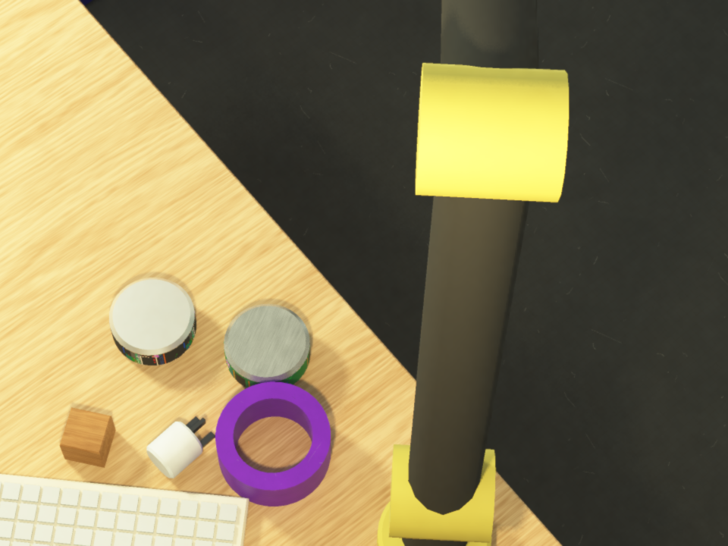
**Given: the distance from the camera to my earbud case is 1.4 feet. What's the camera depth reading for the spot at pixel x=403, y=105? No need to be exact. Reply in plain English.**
Along the camera's viewing axis, the spot at pixel x=403, y=105 is 9 feet out.

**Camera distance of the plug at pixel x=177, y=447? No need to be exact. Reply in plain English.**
The camera sees the plug at pixel x=177, y=447 at a depth of 6 feet.

